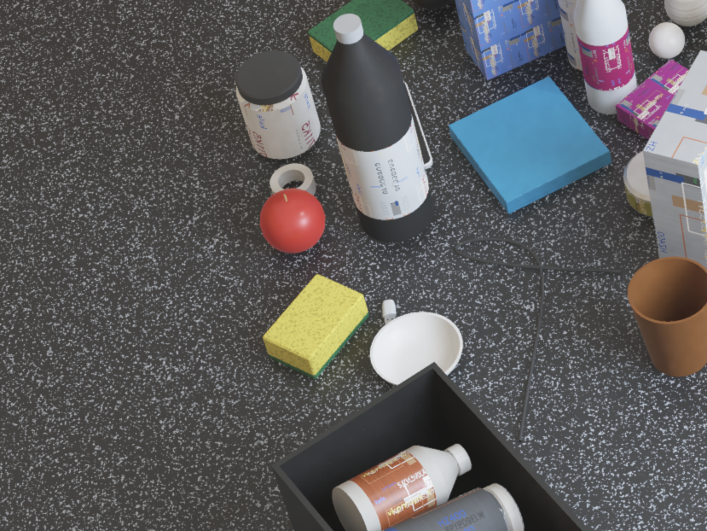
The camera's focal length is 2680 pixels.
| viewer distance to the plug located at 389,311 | 3.01 m. |
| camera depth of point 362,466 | 2.77 m. |
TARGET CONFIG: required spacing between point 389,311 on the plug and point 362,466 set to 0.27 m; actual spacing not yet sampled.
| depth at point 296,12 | 3.36 m. |
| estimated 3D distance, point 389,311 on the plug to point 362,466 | 0.29 m. |
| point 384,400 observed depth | 2.72 m. |
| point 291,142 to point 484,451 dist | 0.59 m. |
